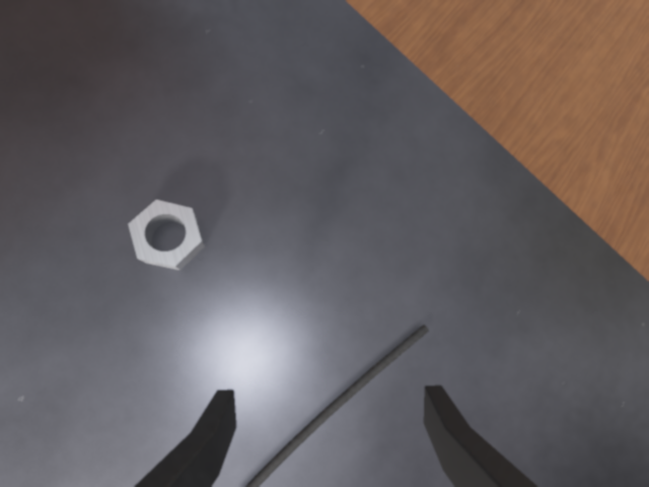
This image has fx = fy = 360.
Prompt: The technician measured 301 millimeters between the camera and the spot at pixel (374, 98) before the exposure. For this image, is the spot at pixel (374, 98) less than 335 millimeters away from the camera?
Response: Yes.

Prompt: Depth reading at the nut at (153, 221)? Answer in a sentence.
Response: The nut at (153, 221) is at a depth of 231 millimeters.

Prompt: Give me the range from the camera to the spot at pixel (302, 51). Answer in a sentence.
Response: Along the camera's viewing axis, the spot at pixel (302, 51) is 295 millimeters out.

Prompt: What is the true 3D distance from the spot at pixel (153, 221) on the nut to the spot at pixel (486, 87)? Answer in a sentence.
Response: Measured point to point, the spot at pixel (153, 221) on the nut and the spot at pixel (486, 87) are 1251 millimeters apart.

